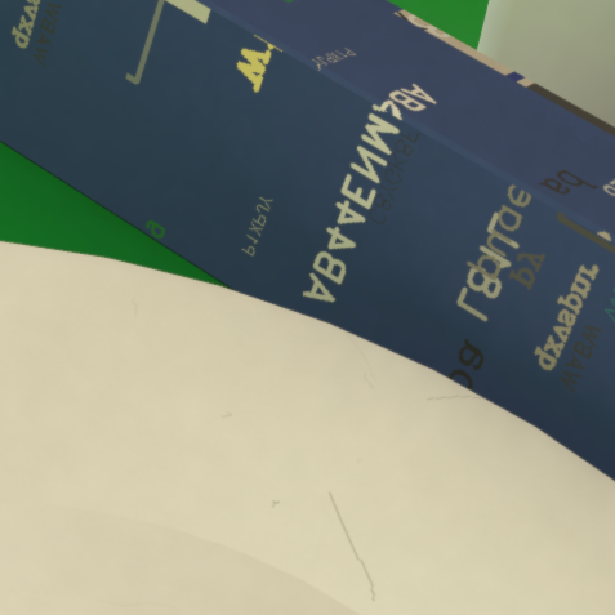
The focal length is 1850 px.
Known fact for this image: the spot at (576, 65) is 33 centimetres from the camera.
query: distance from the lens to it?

33 centimetres

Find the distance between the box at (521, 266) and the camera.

27.2 centimetres

